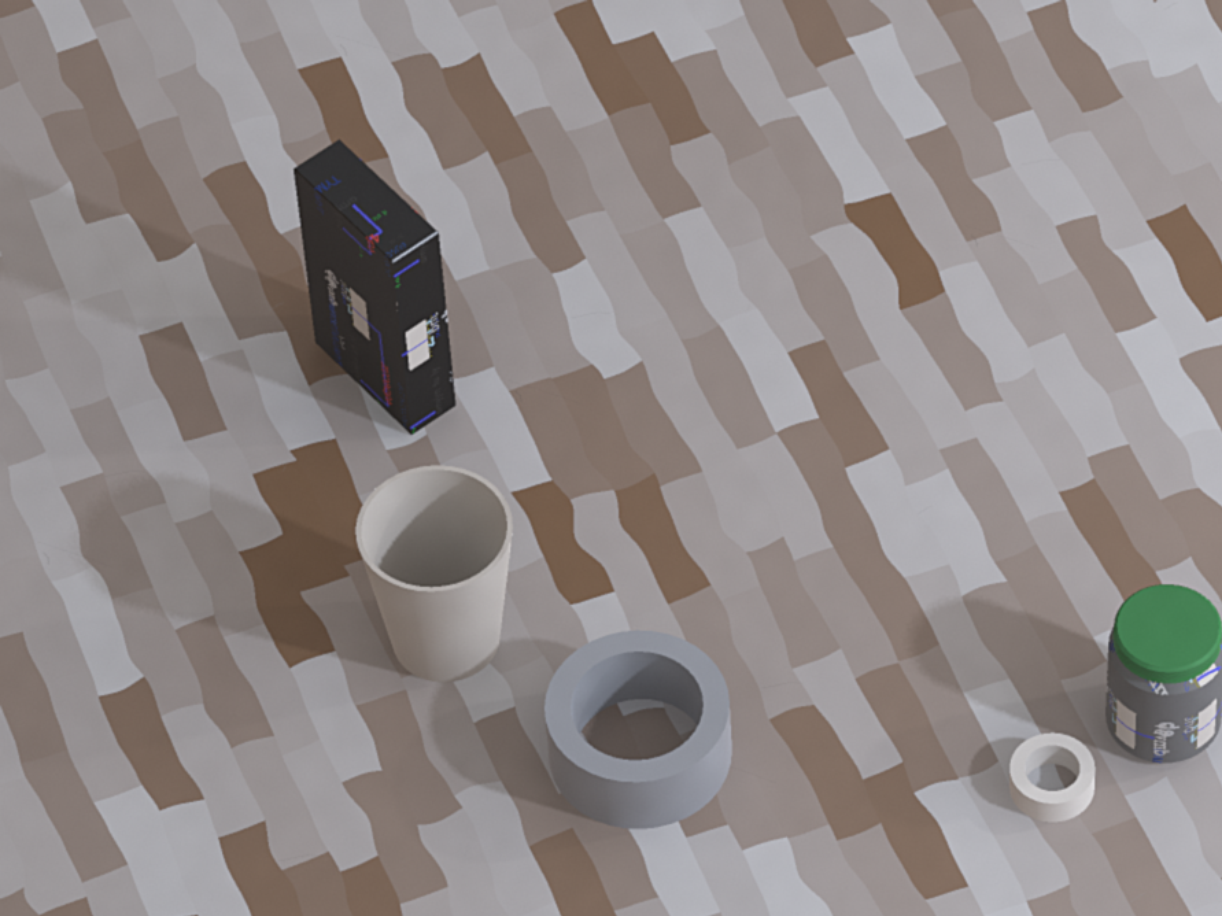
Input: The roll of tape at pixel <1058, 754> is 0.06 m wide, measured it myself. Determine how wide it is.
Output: 0.06 m.
